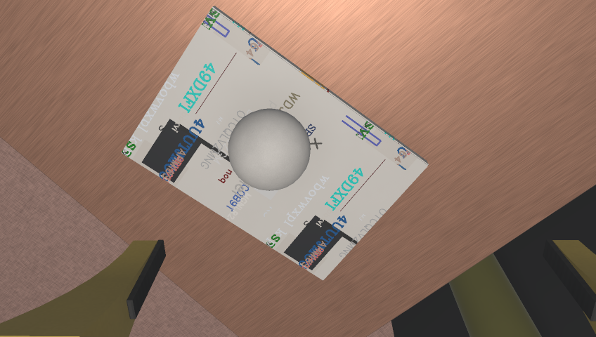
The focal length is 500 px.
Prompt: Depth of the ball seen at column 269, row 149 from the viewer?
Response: 40.1 cm

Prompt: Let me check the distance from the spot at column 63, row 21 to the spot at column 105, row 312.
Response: 41.5 cm

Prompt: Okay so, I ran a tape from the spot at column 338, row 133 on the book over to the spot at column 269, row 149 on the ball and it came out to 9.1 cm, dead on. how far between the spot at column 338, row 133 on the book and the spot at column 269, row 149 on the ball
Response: 9.1 cm

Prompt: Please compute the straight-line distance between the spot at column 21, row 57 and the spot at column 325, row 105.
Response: 28.5 cm

